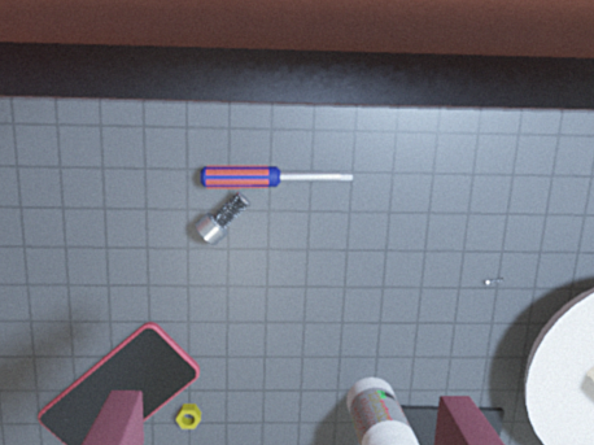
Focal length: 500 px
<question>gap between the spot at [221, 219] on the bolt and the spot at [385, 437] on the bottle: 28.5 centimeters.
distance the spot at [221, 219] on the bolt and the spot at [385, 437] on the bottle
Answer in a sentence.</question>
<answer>From the spot at [221, 219] on the bolt to the spot at [385, 437] on the bottle it is 28.5 centimeters.</answer>
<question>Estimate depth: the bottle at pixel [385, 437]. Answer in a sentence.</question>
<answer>The camera sees the bottle at pixel [385, 437] at a depth of 54.3 centimeters.</answer>
